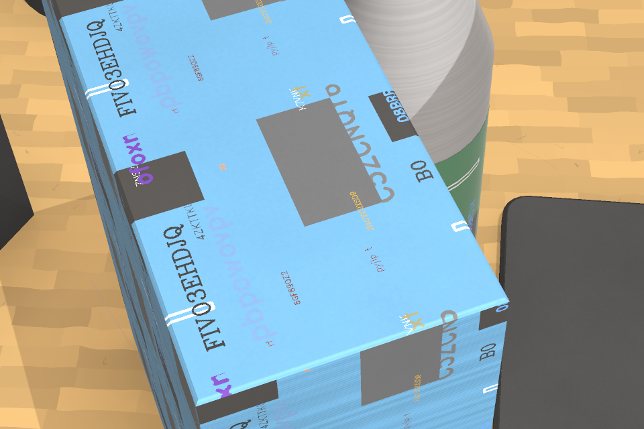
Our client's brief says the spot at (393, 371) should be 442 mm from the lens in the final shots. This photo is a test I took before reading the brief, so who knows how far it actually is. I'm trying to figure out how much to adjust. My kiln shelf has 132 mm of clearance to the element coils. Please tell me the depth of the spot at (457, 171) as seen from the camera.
around 416 mm
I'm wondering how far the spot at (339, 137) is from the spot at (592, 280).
around 253 mm
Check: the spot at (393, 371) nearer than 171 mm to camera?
no
